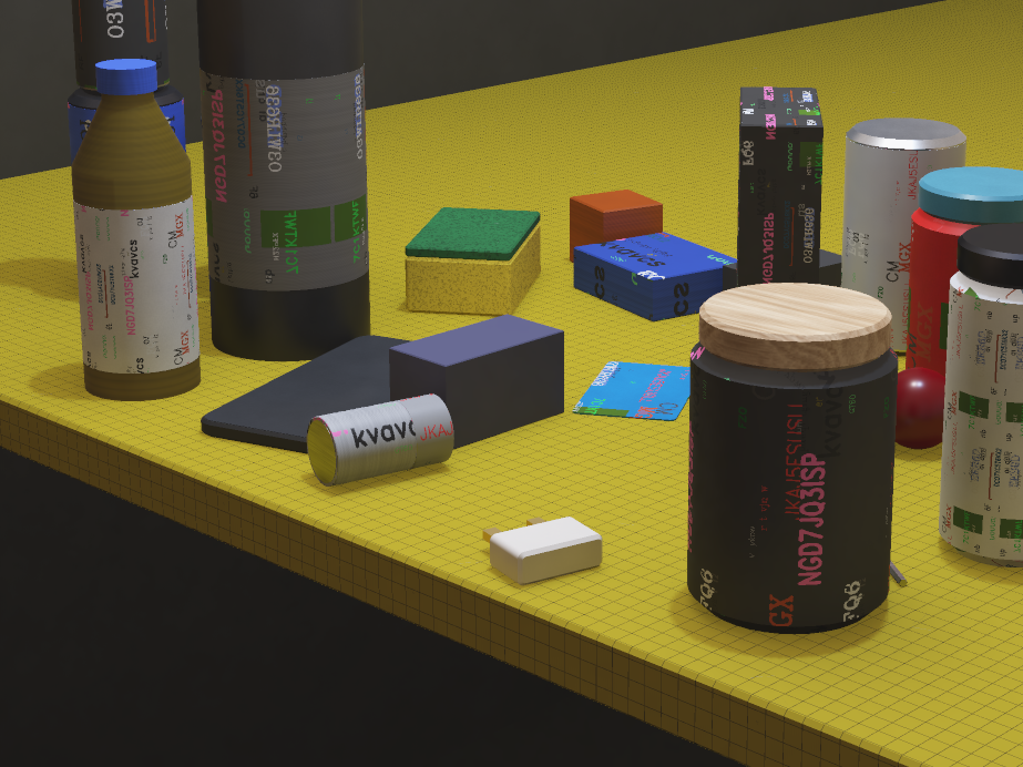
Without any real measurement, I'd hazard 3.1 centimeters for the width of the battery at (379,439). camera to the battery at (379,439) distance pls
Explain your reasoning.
Physical size ≈ 3.2 cm
Opposite edges: (373, 406), (387, 473)
Size in pixels = √((387 − 373)² + (473 − 406)²) = 68 px
Focal length ≈ 2260 px
Depth = focal length × physical size ÷ size in pixels = 2260 × 3.2 ÷ 68 = 106.4 cm
